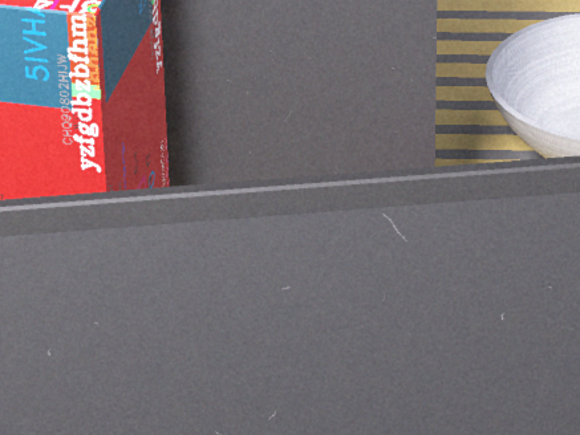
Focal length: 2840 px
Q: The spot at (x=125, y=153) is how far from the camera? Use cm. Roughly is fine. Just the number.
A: 100
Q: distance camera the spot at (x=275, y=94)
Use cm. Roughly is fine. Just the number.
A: 111
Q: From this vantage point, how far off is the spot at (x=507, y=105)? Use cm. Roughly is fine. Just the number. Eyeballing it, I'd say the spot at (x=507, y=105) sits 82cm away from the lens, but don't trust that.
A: 123
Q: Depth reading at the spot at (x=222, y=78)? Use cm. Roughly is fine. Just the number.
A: 110
